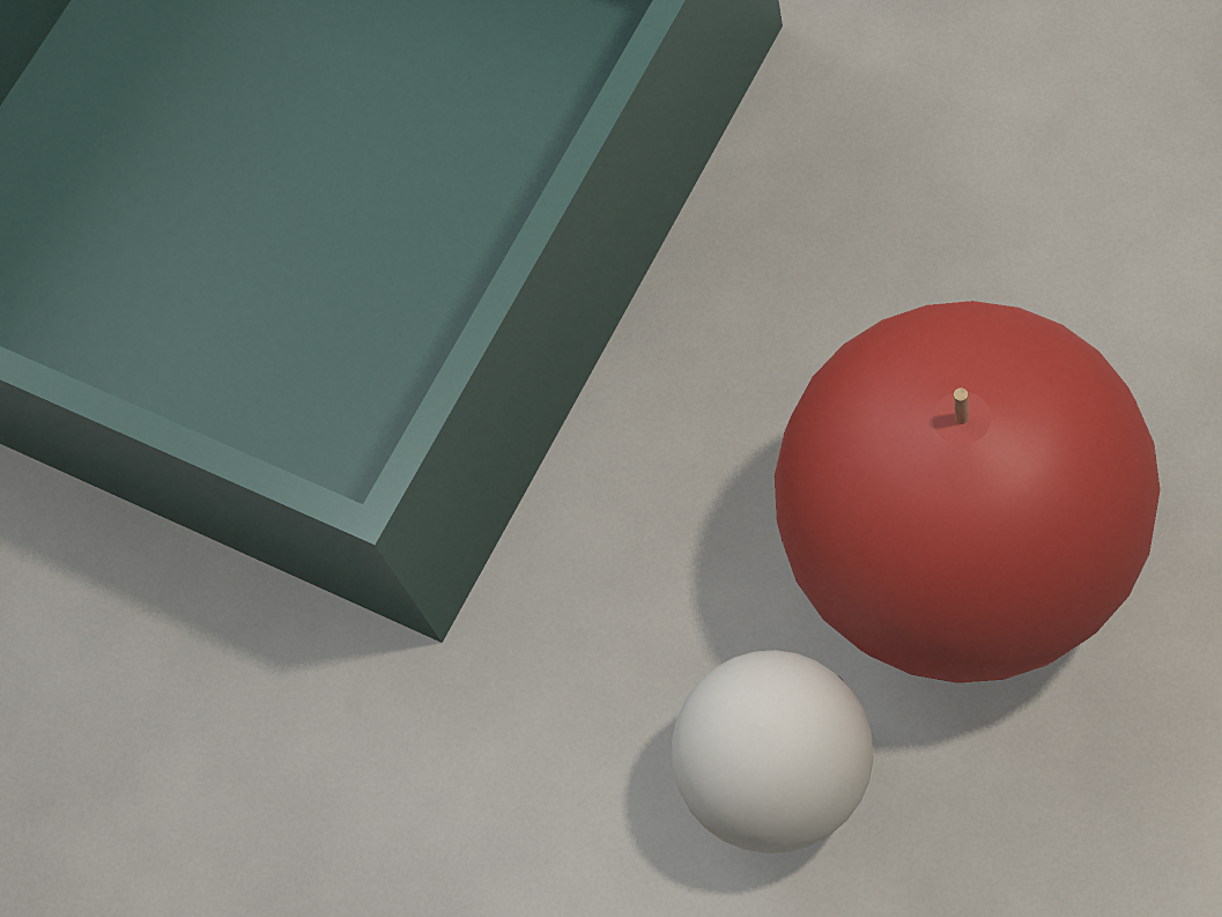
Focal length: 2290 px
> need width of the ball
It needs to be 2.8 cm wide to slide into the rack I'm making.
roughly 3.9 cm
